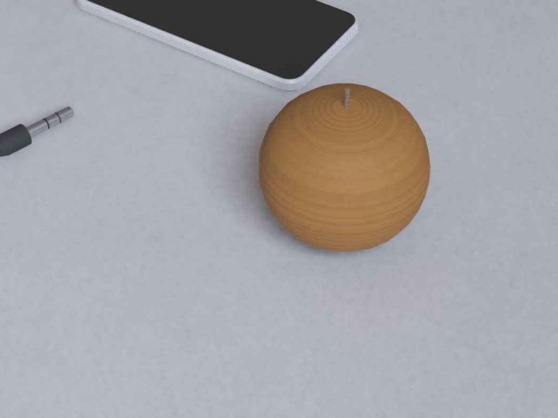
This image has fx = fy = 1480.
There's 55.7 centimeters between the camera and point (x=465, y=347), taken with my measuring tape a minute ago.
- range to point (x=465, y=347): 55.7 centimeters.
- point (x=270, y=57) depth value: 67.4 centimeters.
